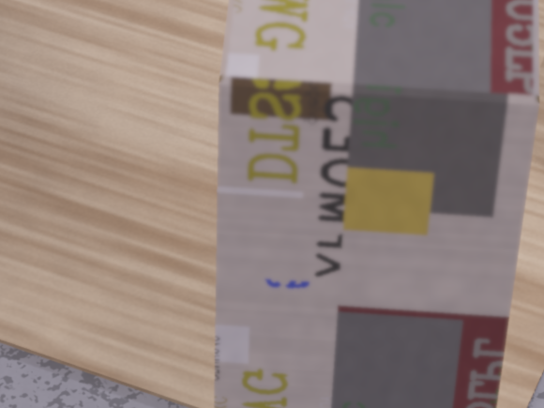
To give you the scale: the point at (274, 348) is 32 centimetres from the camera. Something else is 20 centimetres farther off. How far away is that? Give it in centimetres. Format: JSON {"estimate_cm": 52}
